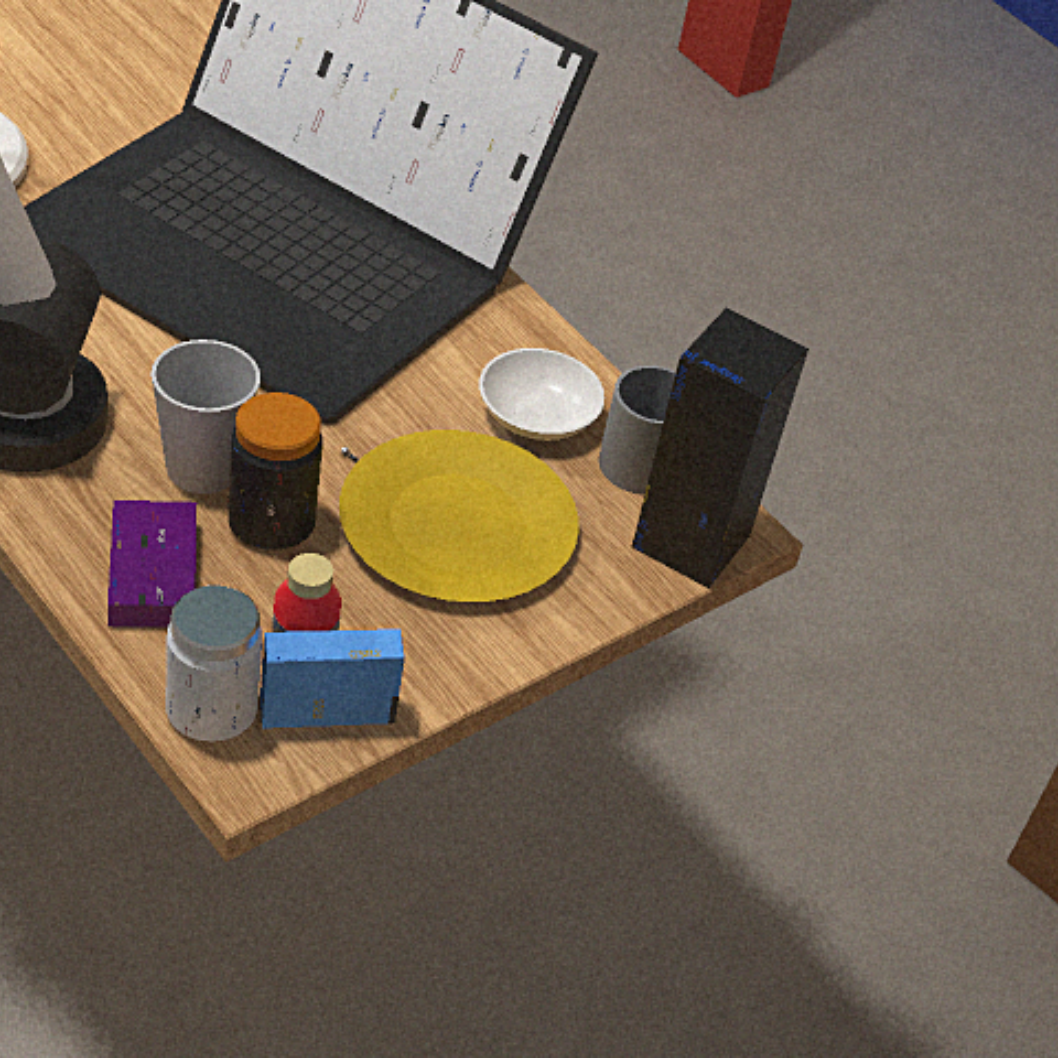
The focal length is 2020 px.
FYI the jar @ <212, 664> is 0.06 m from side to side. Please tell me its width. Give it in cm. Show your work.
Physical span = 6.0 cm (given)
No estimate is needed, so the answer is 6.0 cm.
